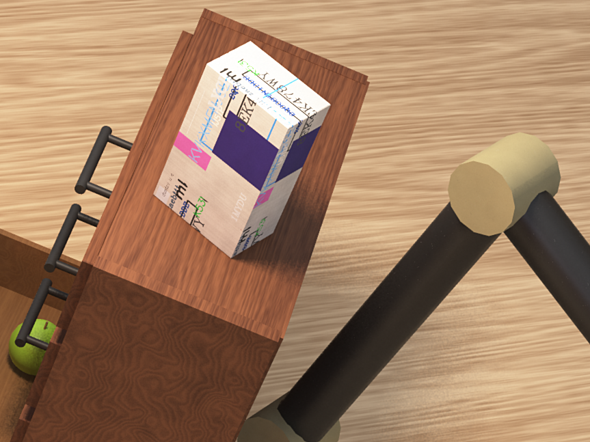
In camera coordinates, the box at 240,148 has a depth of 2.72 metres.
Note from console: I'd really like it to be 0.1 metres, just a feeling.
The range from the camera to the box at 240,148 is 2.72 metres.
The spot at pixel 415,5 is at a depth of 3.98 metres.
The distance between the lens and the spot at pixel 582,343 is 3.57 metres.
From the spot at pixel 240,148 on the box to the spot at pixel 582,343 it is 0.96 metres.
